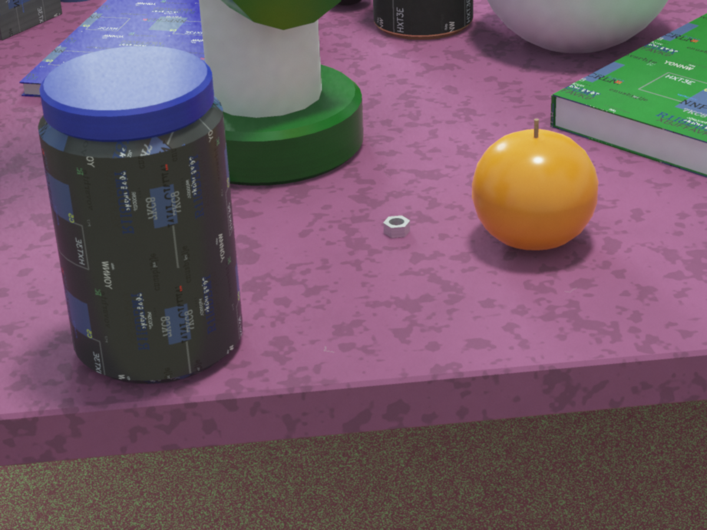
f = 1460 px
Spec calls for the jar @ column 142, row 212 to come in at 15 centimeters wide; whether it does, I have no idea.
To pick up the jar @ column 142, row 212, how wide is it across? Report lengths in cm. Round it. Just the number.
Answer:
8
